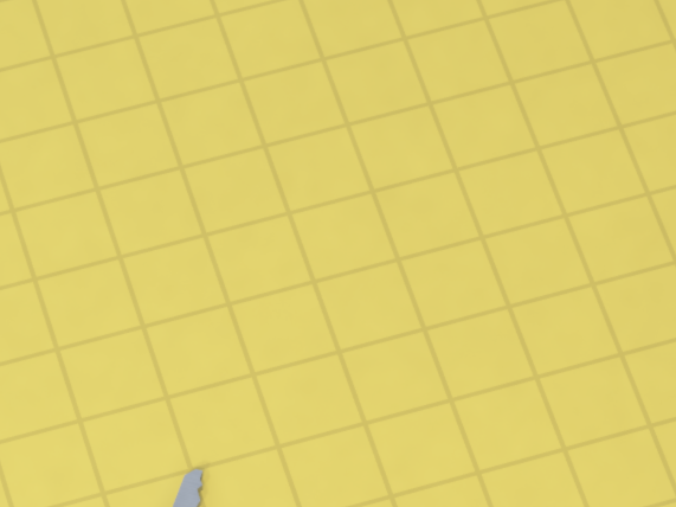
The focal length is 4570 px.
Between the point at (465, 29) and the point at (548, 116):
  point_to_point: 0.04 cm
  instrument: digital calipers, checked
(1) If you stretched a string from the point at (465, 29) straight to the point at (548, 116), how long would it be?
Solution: It looks closer to 0.04 metres, so I'd double-check that 0.04 cm.
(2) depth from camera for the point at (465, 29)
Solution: ~1.5 metres
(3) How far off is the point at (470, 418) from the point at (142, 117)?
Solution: ~0.16 metres
